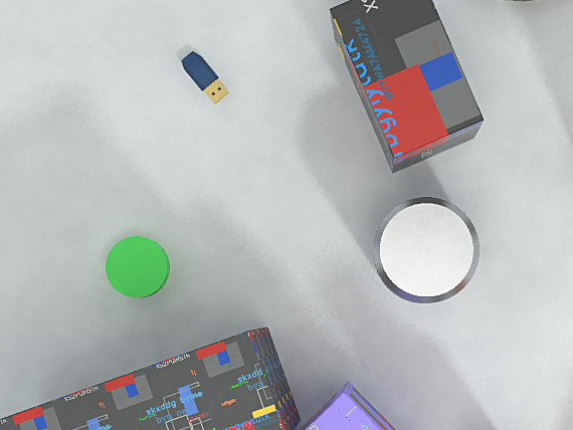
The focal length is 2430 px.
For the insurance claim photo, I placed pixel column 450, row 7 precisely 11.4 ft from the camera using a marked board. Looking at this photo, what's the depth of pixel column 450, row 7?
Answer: The z-distance from the camera to pixel column 450, row 7 is 11.4 ft.
